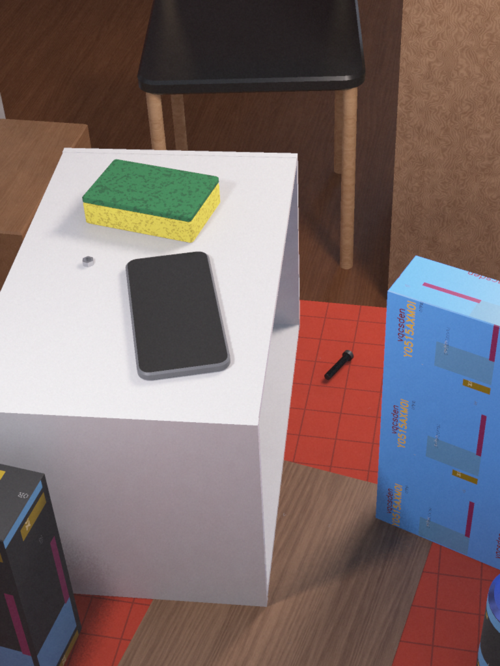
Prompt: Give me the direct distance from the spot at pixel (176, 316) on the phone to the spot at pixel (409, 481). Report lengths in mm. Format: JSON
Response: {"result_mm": 268}

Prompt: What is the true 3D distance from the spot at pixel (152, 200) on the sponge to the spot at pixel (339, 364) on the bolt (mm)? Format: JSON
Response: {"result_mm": 315}

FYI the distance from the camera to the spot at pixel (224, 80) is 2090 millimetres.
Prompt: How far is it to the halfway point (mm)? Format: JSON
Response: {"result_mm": 1045}

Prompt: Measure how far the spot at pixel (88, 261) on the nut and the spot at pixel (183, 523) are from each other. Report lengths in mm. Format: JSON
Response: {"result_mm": 254}

